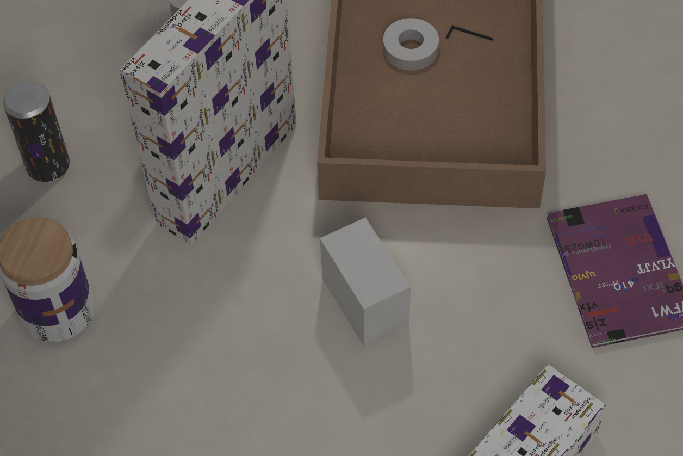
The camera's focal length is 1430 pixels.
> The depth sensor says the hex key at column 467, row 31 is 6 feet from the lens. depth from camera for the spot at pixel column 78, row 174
5.7 feet from the camera.
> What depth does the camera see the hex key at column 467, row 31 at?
That's given as 6 feet.
